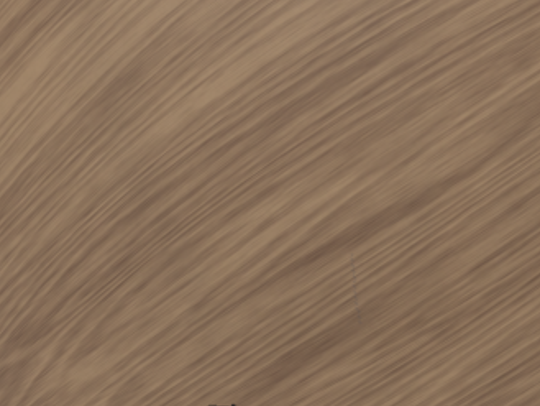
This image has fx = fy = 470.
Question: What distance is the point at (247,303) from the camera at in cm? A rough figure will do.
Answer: 13

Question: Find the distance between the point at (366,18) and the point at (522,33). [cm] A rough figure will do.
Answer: 4

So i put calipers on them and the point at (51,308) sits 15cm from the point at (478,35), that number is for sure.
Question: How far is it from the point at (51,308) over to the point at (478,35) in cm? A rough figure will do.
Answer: 15

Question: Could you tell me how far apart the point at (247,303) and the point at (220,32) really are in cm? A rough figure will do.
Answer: 7

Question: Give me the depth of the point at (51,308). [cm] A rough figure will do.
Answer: 14

